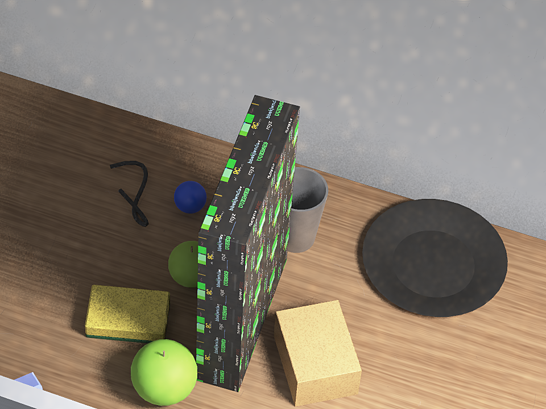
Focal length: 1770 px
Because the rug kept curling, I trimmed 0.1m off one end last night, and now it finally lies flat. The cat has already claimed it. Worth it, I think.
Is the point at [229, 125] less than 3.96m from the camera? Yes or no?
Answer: Yes.
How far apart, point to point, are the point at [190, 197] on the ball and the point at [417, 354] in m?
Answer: 0.36m.
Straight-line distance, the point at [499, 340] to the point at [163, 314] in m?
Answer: 0.42m.
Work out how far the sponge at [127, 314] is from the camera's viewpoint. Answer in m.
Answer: 2.19m.
